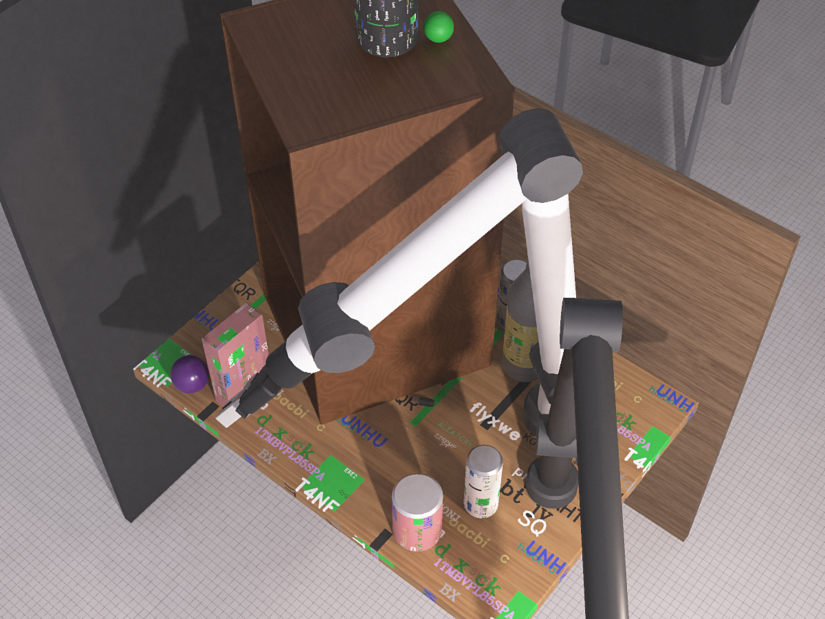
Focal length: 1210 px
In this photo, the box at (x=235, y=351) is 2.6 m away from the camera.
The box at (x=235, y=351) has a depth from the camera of 2.6 m.
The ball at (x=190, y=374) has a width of 0.08 m.
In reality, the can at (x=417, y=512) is 0.1 m wide.
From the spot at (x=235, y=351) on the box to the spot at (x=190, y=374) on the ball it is 0.17 m.
